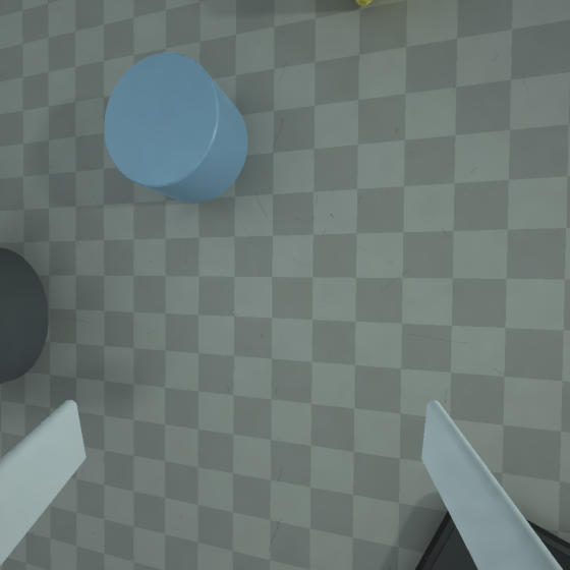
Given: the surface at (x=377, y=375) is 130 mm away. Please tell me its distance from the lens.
No need to estimate: it's 130 mm.

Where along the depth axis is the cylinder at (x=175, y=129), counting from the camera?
Depth: 120 mm.

